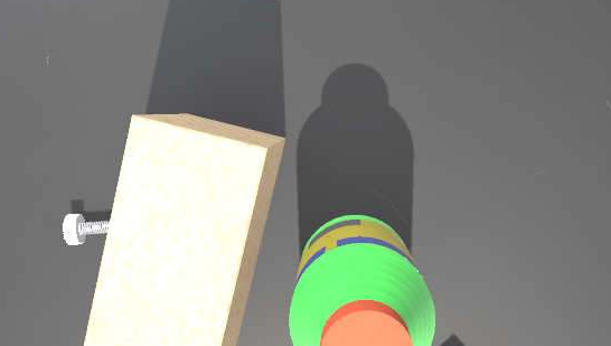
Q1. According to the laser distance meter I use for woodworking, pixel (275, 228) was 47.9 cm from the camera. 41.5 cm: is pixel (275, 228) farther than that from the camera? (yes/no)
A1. yes

